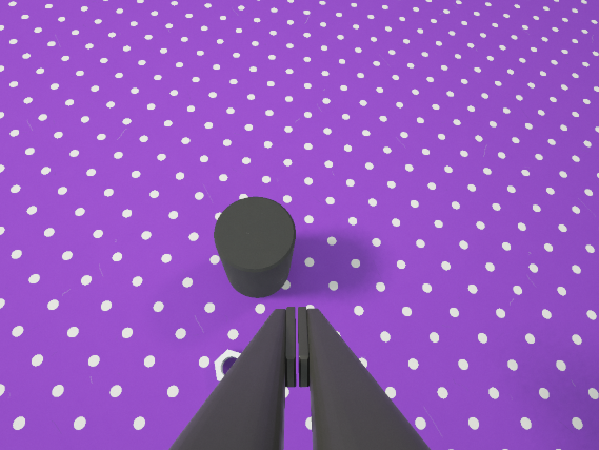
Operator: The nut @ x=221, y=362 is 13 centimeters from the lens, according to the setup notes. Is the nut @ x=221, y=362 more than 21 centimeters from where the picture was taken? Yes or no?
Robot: no
